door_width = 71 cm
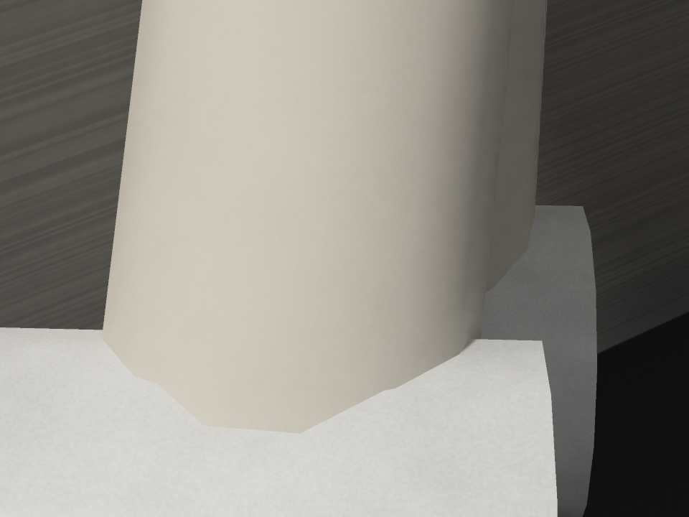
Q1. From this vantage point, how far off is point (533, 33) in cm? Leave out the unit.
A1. 35.2

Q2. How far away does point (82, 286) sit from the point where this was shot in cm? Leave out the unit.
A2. 47.7

